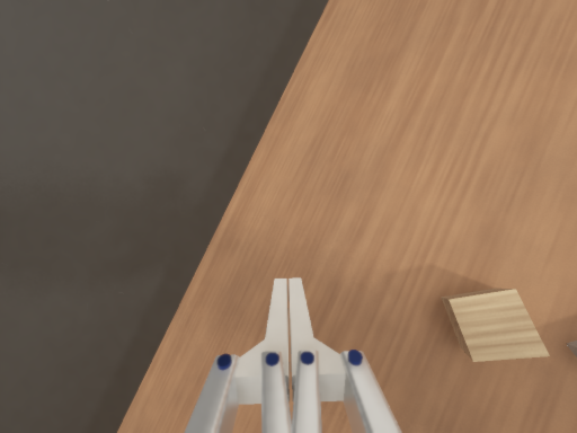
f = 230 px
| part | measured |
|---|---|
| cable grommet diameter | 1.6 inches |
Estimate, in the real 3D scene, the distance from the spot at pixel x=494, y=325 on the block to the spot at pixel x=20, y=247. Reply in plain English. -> roughly 21.5 inches
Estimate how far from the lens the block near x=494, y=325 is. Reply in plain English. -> The camera is 4.7 inches from the block near x=494, y=325.
